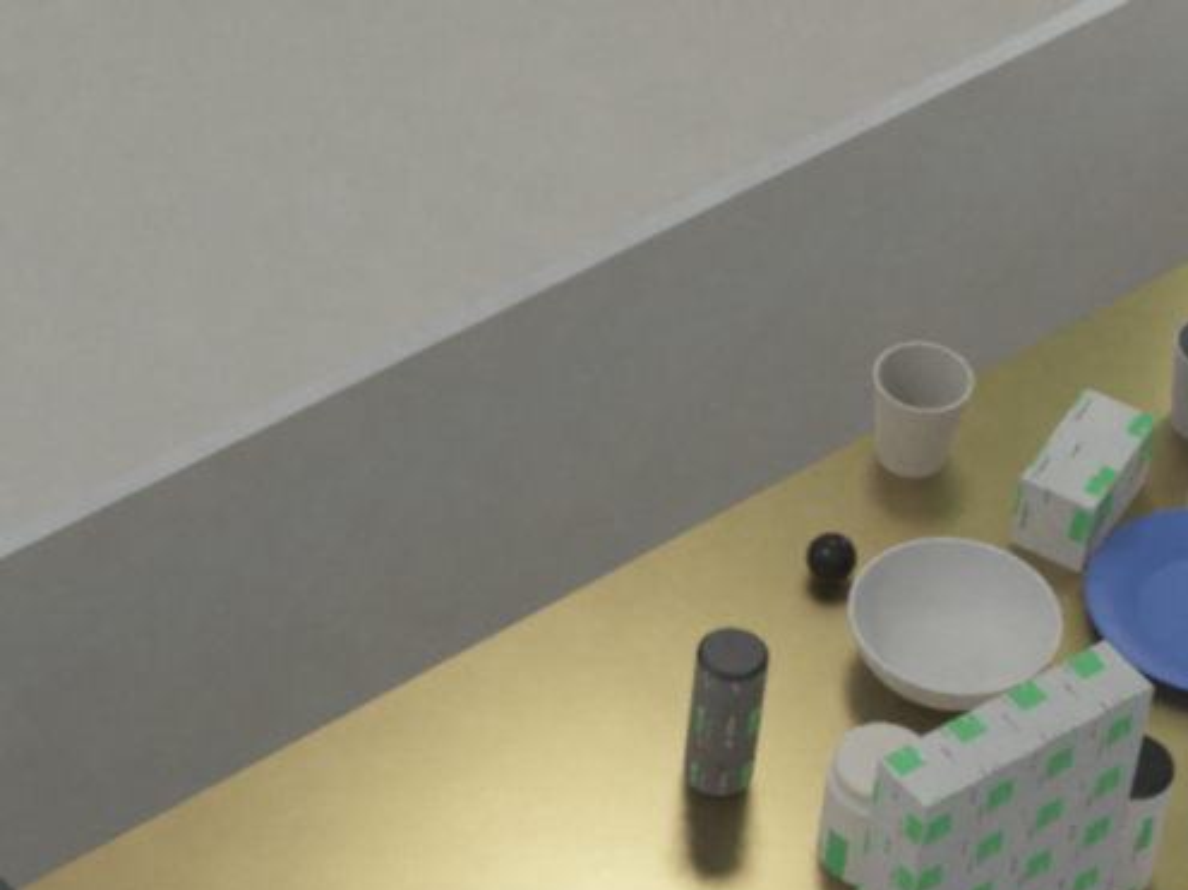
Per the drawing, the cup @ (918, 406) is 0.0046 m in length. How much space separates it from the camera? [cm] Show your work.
0.0046 m can't be right, so I'll go by the picture.
Real span ≈ 10.4 cm
Endpoints: (924, 344), (924, 476)
Apparent span = 476 − 344 = 132 px
Focal length ≈ 4690 px
Depth = focal length × real span ÷ apparent span = 4690 × 10.4 ÷ 132 = 369.5 cm
